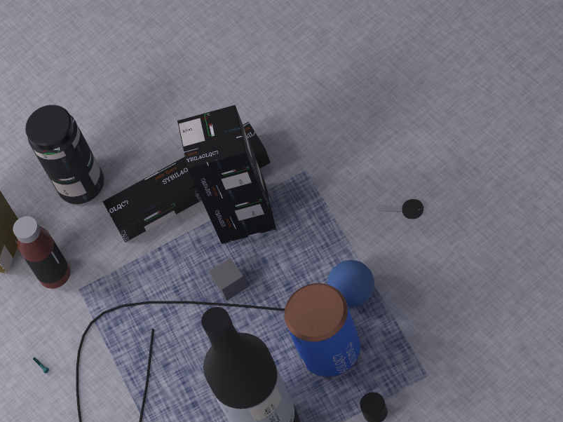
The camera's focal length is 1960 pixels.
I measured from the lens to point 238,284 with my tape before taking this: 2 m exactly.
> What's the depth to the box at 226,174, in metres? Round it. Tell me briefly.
The camera sees the box at 226,174 at a depth of 1.9 m.
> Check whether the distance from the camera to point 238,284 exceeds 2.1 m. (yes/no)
No.
